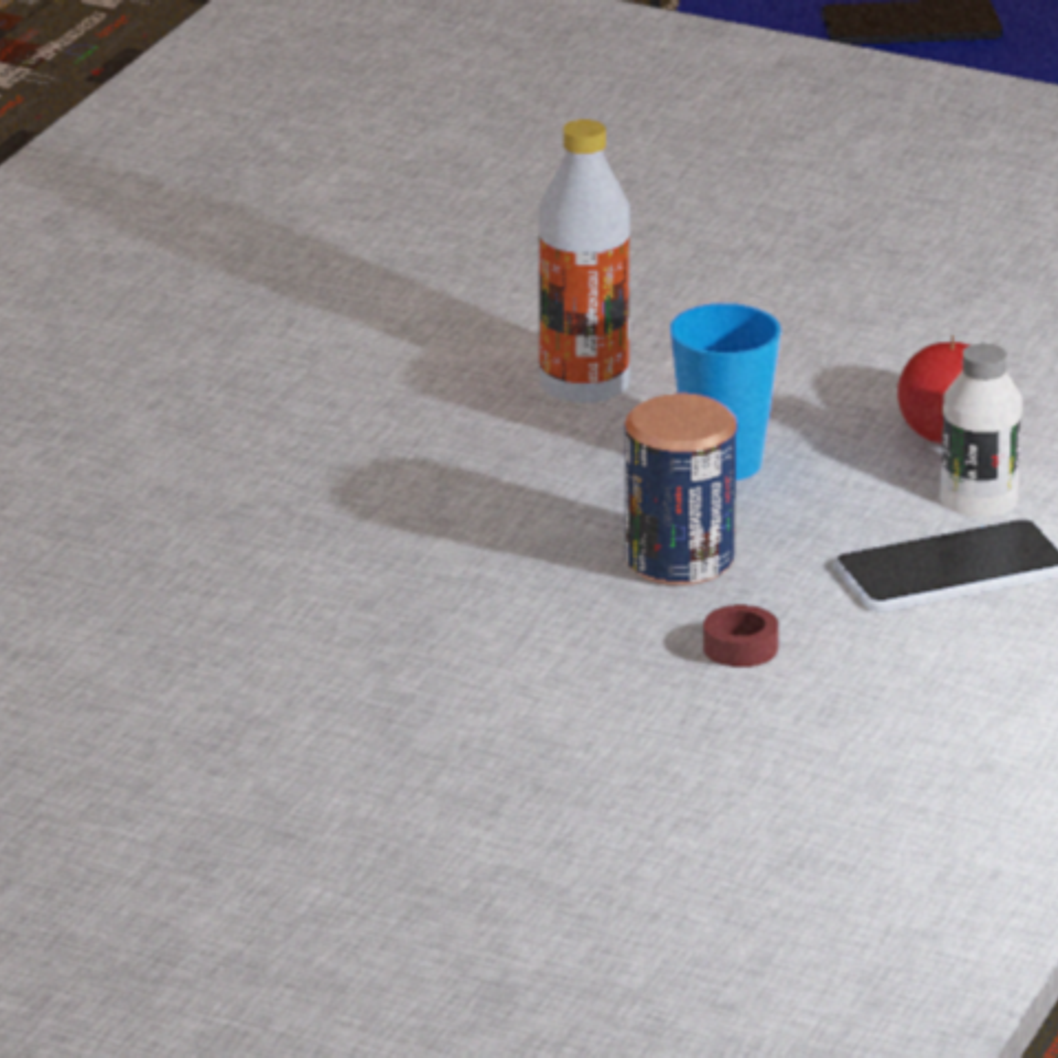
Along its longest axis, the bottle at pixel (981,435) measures 0.12 m.
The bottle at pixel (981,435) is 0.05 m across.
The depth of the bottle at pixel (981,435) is 3.48 m.
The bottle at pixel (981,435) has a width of 0.05 m.
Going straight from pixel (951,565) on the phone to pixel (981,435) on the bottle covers 0.1 m.
